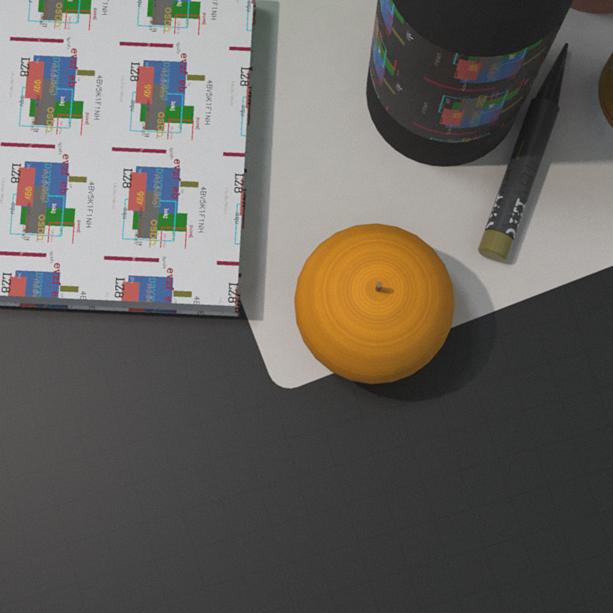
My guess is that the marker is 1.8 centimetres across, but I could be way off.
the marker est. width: 1.4 centimetres
